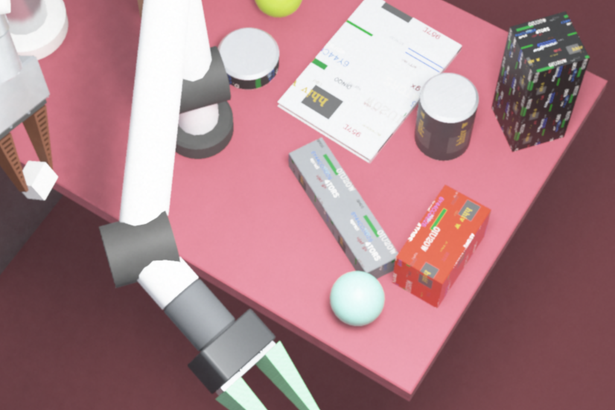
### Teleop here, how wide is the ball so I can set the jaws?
roughly 0.07 meters

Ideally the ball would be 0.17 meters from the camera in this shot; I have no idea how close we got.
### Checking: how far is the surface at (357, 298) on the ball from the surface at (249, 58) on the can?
roughly 0.39 meters

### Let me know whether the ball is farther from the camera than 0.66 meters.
yes

